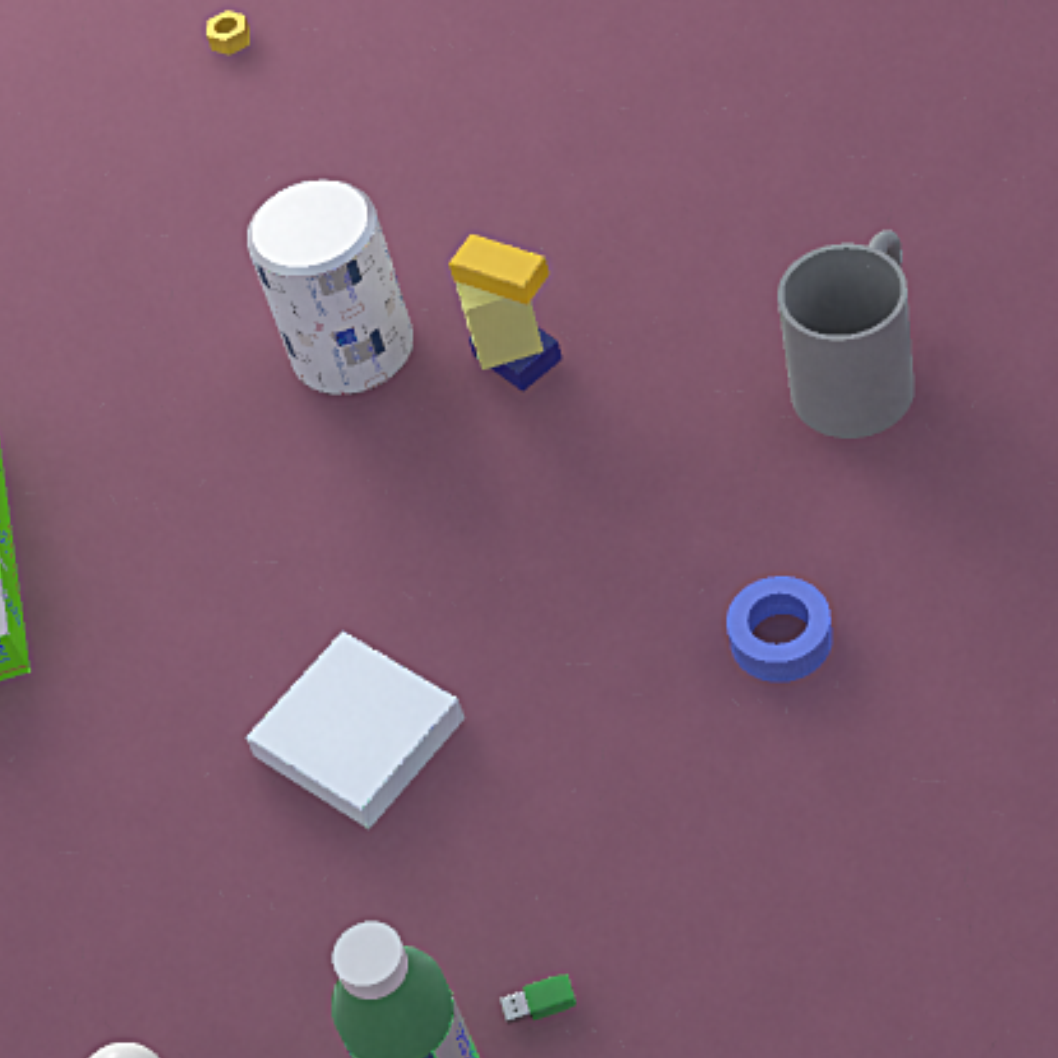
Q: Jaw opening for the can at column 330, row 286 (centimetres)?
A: Approx. 7.1 centimeters.
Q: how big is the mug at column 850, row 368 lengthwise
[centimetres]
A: Approx. 10.6 centimeters.
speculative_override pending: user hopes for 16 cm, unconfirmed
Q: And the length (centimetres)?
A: Approx. 10.6 centimeters.
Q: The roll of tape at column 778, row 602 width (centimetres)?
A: Approx. 5.2 centimeters.
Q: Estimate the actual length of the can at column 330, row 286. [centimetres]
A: Approx. 12.4 centimeters.
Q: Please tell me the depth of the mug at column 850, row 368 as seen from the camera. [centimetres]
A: Approx. 131.7 centimeters.
